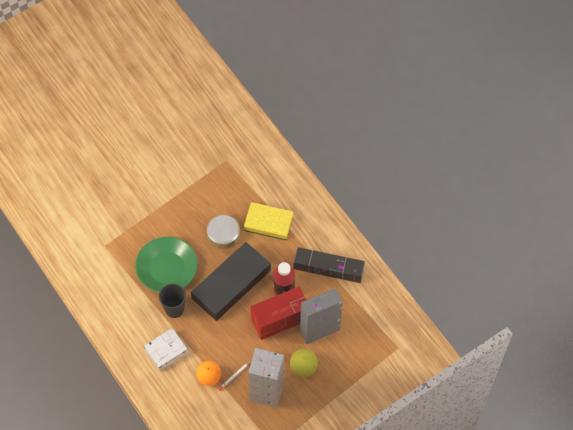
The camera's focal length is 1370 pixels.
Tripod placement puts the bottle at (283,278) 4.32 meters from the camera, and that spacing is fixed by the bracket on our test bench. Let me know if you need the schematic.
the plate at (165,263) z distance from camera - 4.48 meters.
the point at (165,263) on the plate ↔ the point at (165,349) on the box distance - 0.32 meters.
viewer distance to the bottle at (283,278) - 4.32 meters.
